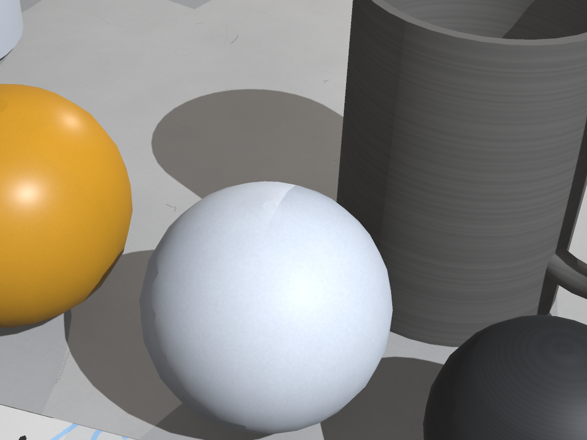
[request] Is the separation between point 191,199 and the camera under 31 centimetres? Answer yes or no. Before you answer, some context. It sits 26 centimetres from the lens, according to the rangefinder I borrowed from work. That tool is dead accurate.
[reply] Yes.
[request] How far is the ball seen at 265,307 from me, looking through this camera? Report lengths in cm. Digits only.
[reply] 17
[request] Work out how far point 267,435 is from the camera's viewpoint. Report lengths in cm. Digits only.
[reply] 20
